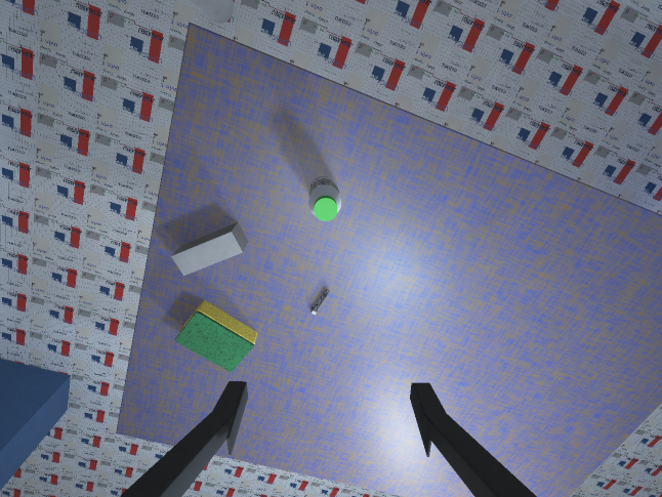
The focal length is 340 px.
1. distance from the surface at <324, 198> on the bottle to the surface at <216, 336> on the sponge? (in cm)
It's about 32 centimeters.
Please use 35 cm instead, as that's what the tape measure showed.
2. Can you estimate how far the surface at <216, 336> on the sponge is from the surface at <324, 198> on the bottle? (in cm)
You said it's 35 centimeters.
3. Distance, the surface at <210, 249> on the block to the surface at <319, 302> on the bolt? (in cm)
I get 22.2 centimeters.
